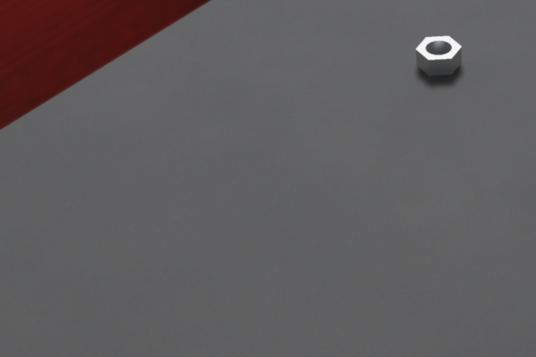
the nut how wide about 0.011 m
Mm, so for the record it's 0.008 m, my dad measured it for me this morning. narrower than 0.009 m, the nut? yes
